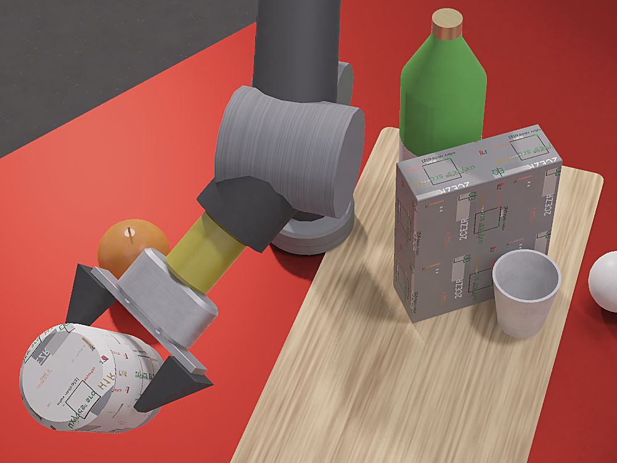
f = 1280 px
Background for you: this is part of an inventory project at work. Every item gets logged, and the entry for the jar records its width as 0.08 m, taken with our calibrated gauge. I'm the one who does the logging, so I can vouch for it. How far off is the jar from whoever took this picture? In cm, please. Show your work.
Real size = 8.0 cm (from the question)
Edge pixels: (20, 374), (150, 381)
Apparent size = sqrt((150 - 20)^2 + (381 - 374)^2) = 130 px
Depth = focal length * real size / apparent size = 1280 * 8.0 / 130 = 78.8 cm
